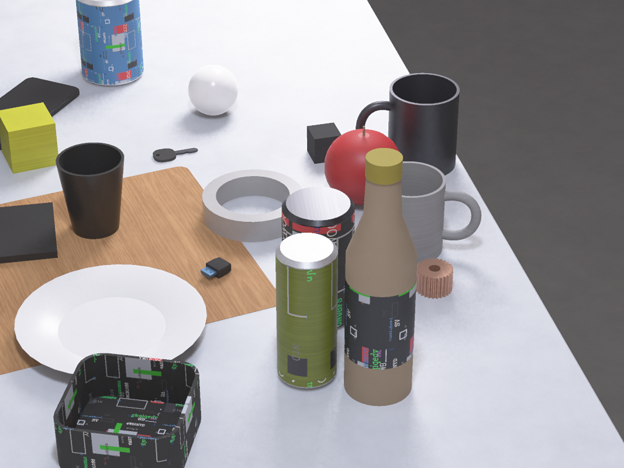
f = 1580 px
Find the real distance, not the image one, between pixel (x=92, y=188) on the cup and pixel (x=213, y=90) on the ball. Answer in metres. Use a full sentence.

The straight-line distance between pixel (x=92, y=188) on the cup and pixel (x=213, y=90) on the ball is 0.27 m.

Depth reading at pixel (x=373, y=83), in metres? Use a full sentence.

The depth of pixel (x=373, y=83) is 1.88 m.

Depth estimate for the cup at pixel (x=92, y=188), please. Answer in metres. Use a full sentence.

Relative to the camera, the cup at pixel (x=92, y=188) sits at a depth of 1.55 m.

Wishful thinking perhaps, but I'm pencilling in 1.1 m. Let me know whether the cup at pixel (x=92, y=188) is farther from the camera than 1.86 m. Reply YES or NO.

NO

